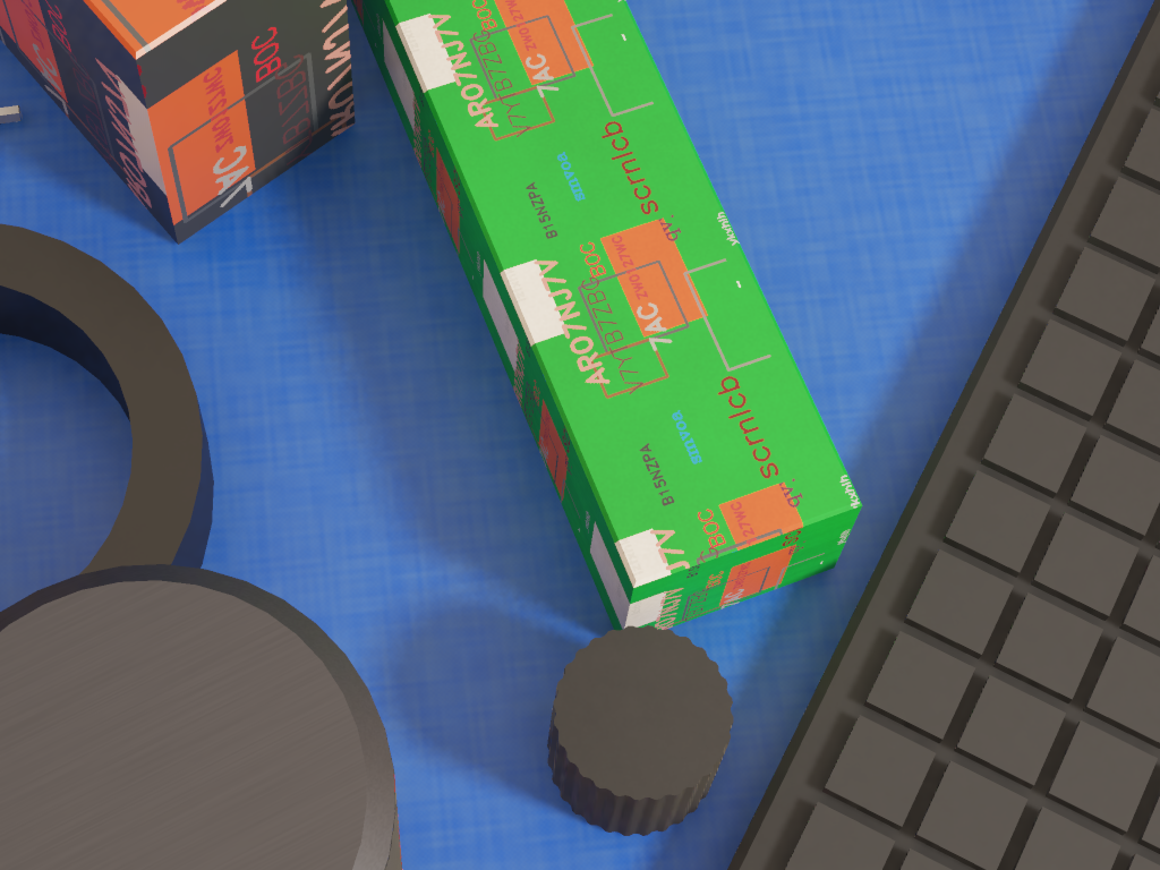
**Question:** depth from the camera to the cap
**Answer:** Around 42.8 centimeters.

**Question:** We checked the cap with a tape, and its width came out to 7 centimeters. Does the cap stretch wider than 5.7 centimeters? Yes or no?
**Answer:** Yes.

